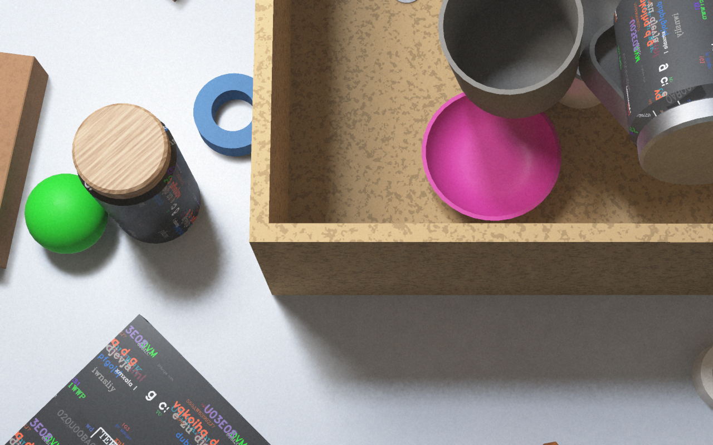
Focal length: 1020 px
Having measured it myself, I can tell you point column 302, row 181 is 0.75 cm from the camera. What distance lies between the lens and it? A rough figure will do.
Roughly 0.75 m. The 0.75 cm figure must have the wrong number or unit.
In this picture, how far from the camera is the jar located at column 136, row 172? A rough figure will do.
~0.62 m
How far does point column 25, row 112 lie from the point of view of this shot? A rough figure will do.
~0.74 m
